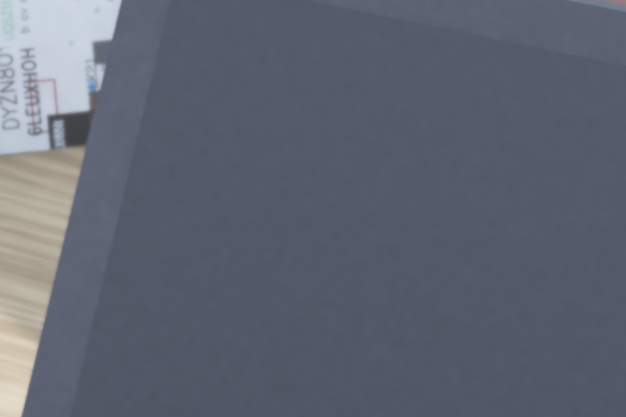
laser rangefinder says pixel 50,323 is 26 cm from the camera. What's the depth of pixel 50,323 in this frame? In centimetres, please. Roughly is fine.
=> 26 cm
